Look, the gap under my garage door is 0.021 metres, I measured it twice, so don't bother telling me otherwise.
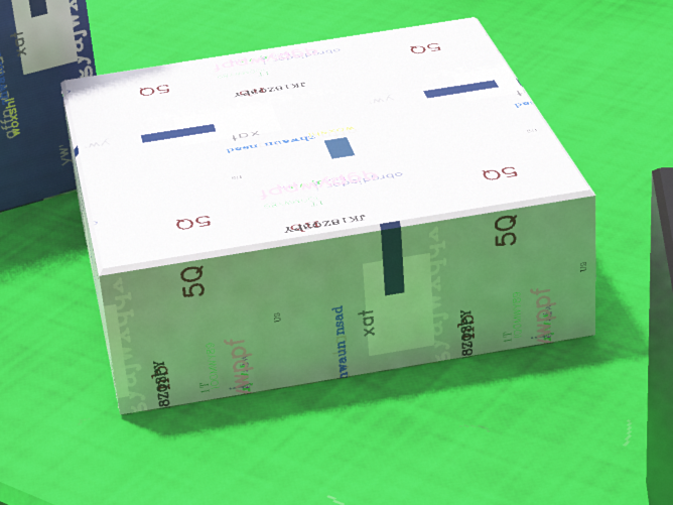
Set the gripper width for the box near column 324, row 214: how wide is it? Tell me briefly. The box near column 324, row 214: about 0.082 metres.
